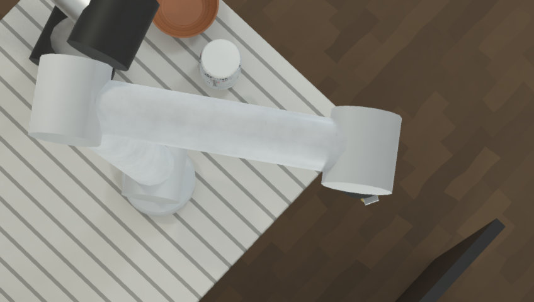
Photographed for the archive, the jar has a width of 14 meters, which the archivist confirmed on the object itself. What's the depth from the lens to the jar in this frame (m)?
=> 2.98 meters.
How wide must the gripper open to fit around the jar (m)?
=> It looks closer to 0.07 meters, so I'd double-check that 14 meters.
